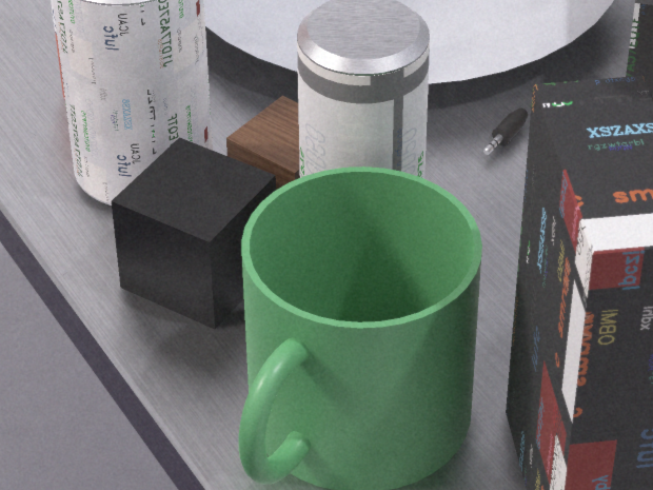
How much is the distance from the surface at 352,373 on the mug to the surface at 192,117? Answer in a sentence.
The segment joining the surface at 352,373 on the mug and the surface at 192,117 has a length of 19.4 centimeters.

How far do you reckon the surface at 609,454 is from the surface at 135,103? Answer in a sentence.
The direct distance between the surface at 609,454 and the surface at 135,103 works out to 27.9 centimeters.

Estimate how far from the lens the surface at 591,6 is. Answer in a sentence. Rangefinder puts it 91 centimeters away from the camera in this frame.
The surface at 591,6 sits 91 centimeters from the camera.

